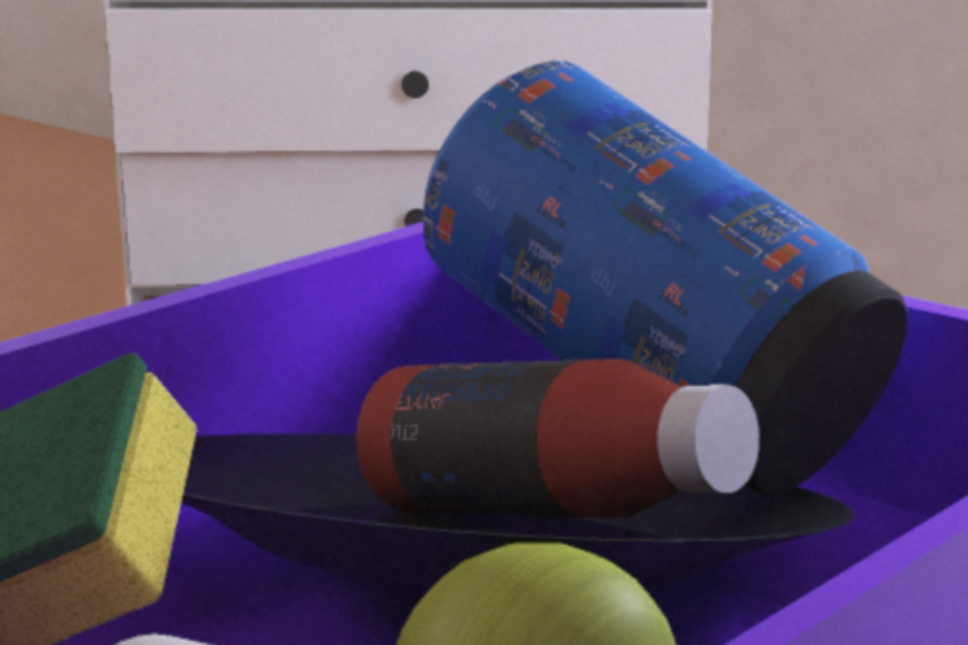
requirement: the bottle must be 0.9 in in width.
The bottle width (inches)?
1.8 in
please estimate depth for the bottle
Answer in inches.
22.6 in
